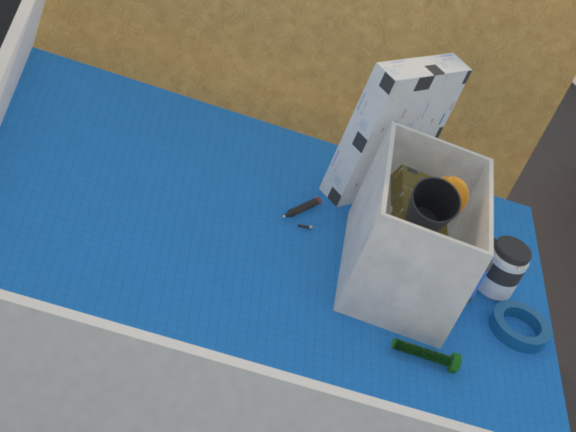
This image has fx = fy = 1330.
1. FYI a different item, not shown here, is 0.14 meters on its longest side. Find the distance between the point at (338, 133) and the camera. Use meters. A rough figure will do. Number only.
2.9
